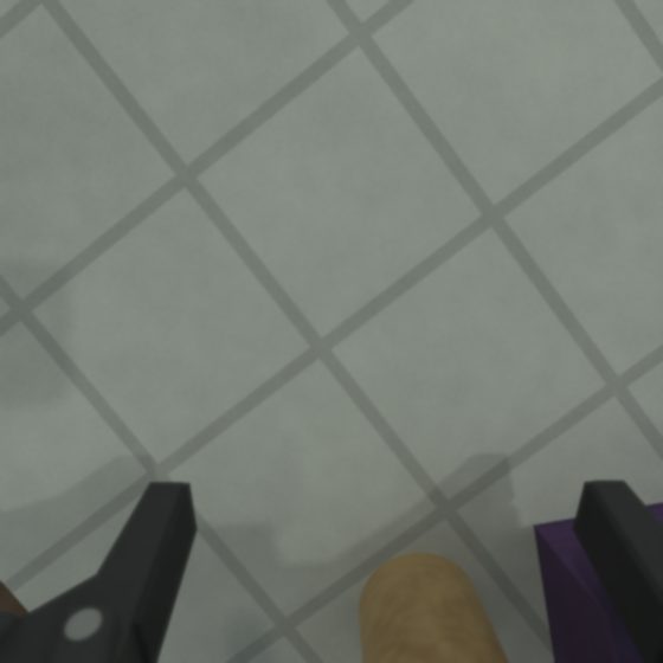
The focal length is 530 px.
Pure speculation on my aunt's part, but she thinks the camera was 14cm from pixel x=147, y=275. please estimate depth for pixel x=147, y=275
~12cm

